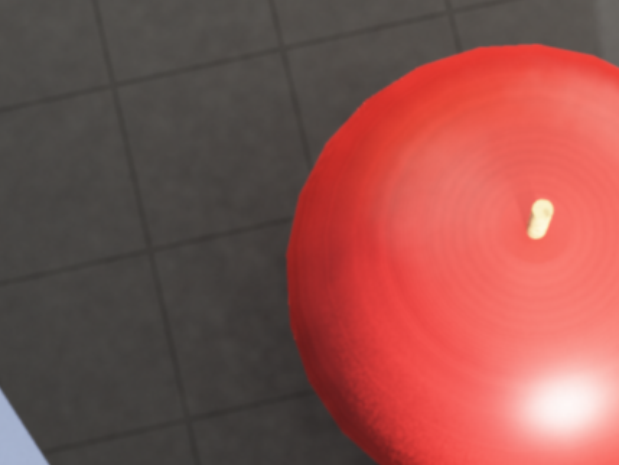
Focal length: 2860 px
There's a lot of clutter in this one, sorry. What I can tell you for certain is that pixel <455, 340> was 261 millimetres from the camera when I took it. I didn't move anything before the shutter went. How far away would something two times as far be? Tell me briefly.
It works out to 522 millimetres.

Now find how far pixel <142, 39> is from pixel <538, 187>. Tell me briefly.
It comes to 63 millimetres.

